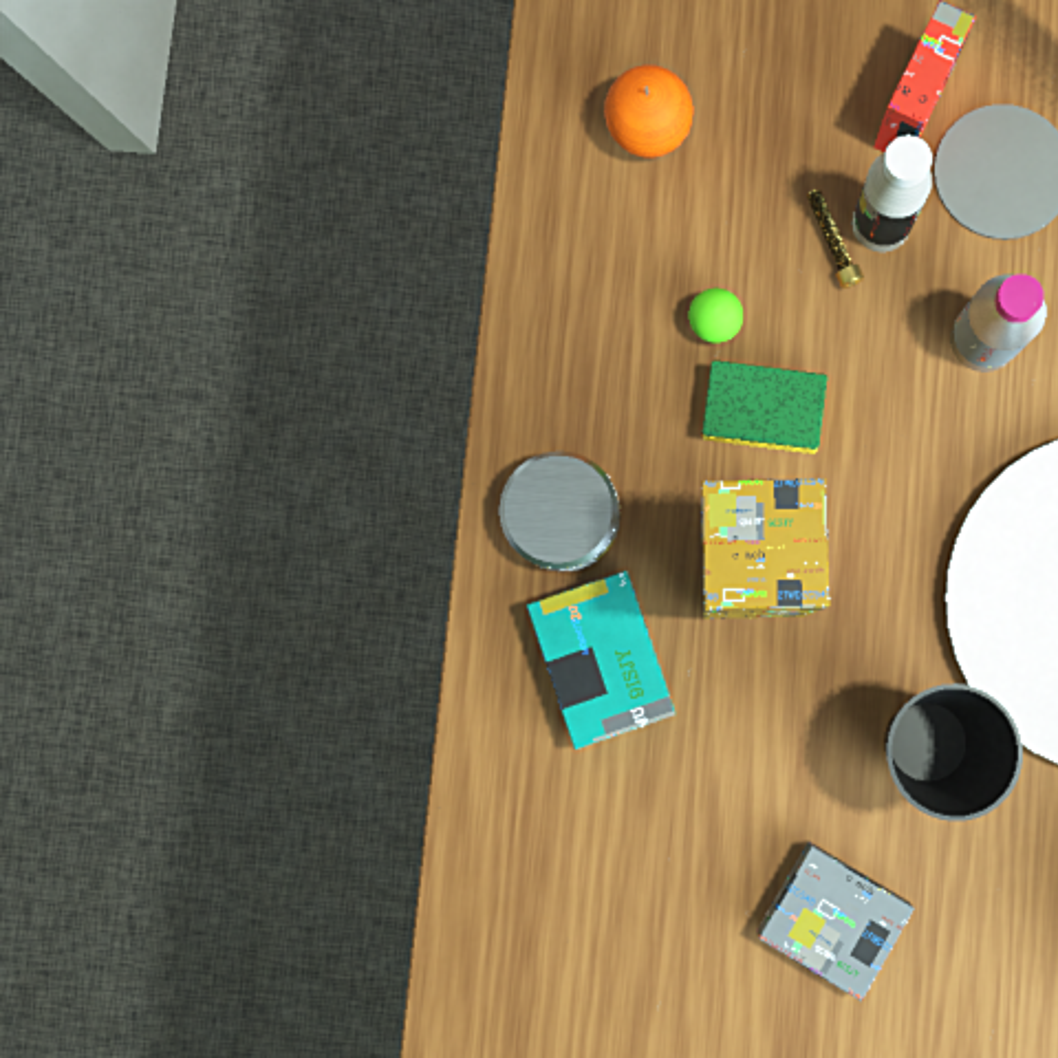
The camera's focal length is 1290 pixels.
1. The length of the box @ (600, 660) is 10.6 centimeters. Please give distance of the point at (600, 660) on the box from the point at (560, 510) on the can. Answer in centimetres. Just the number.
11.1
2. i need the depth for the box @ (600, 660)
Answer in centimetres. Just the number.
91.8
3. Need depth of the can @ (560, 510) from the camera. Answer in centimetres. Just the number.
92.6
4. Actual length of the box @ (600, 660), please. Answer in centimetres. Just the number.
10.6
